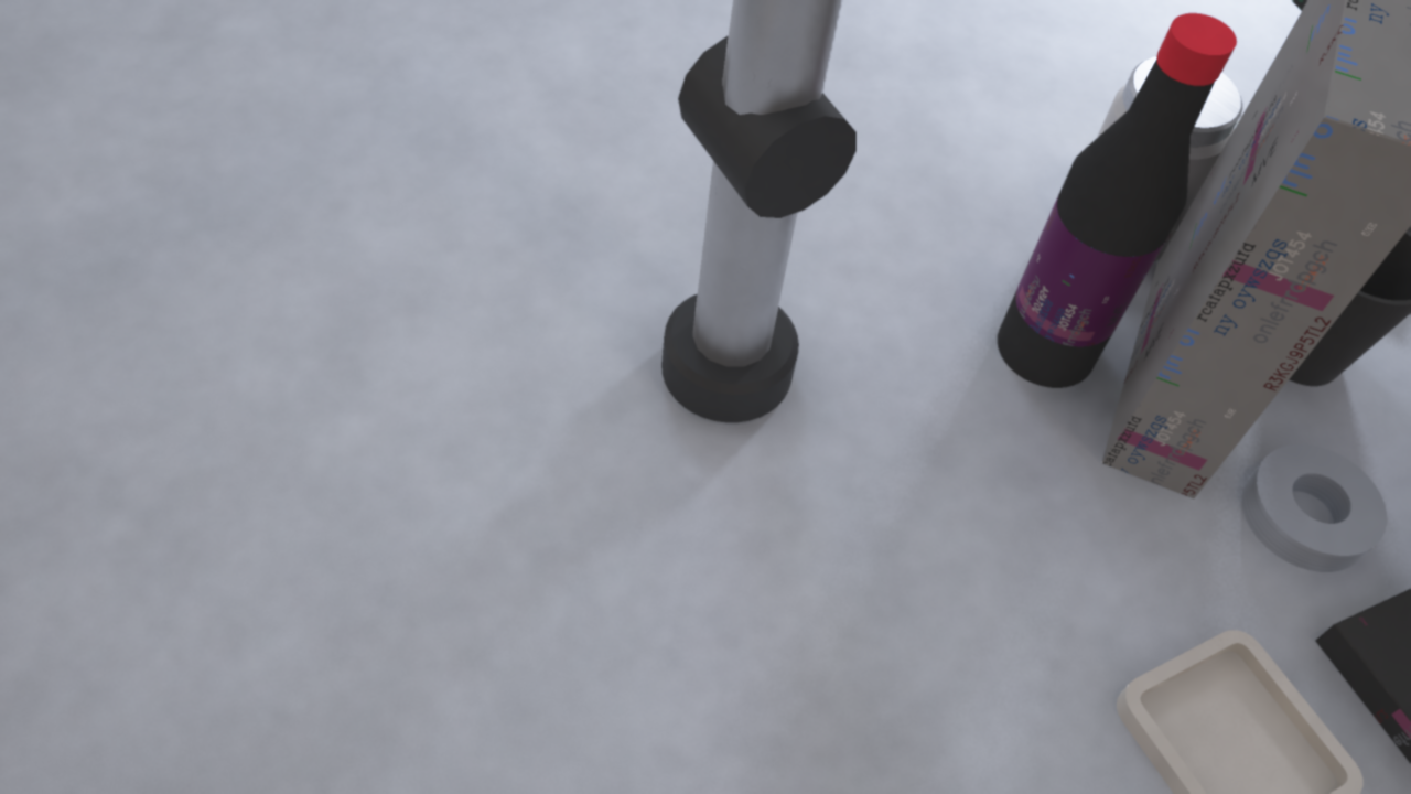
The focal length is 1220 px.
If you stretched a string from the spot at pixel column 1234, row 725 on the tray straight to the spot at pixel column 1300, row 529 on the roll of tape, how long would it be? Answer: 11.9 cm
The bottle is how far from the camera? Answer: 60.6 cm
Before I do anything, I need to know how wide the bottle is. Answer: 5.9 cm
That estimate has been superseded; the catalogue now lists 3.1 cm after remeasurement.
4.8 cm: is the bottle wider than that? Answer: No
